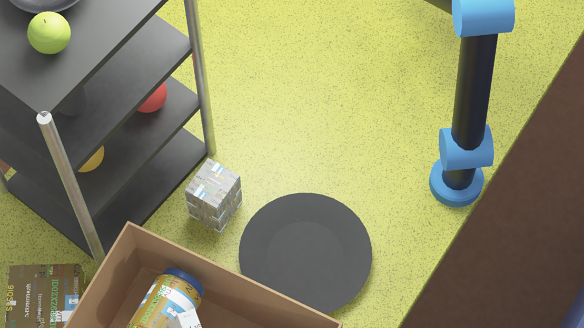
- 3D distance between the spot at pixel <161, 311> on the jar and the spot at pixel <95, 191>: 0.24 m
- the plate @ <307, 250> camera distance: 2.24 m
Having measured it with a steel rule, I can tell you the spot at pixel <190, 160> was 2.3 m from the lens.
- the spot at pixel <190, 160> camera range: 2.3 m
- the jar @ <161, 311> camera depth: 2 m
